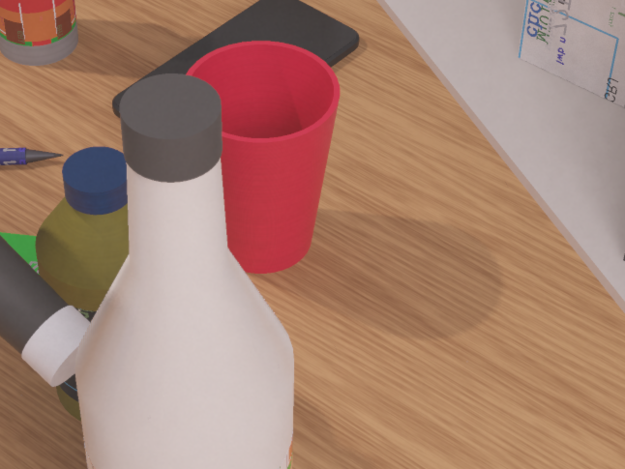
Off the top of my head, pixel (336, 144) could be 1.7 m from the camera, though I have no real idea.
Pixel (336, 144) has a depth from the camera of 0.9 m.
